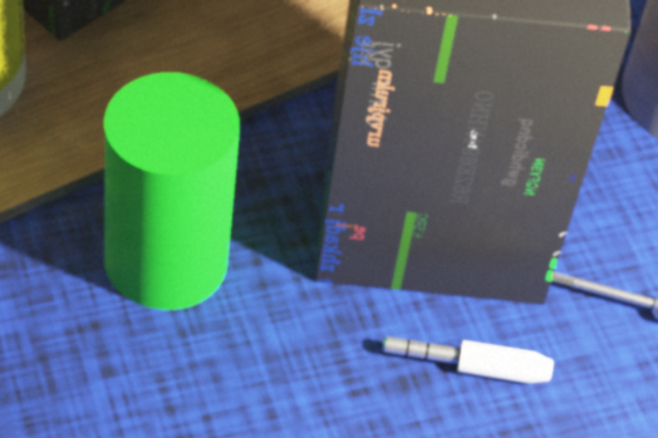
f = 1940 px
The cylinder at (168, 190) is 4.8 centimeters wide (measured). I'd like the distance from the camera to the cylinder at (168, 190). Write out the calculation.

True size: about 4.8 cm (your figure)
Endpoints: (104, 190), (232, 192)
Size in the image = sqrt((232 - 104)^2 + (192 - 190)^2) = 128 px
Depth = focal length * true size / size in the image = 1940 * 4.8 / 128 = 72.8 cm
